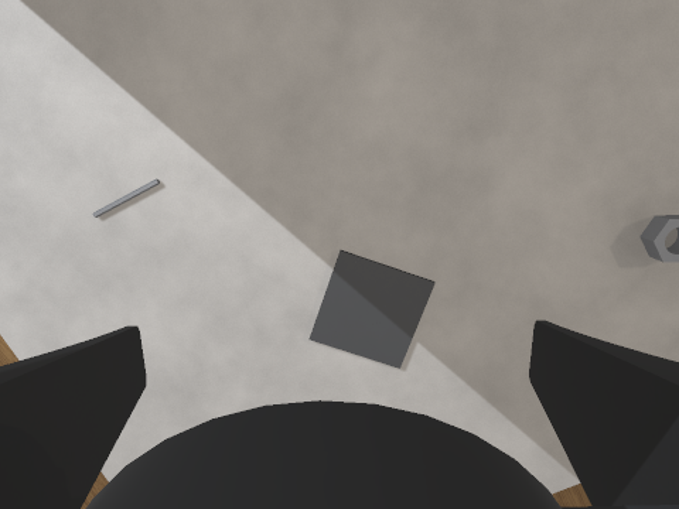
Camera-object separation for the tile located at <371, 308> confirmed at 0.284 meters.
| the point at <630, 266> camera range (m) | 0.273 |
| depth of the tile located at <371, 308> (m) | 0.284 |
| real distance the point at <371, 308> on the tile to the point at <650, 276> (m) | 0.175 |
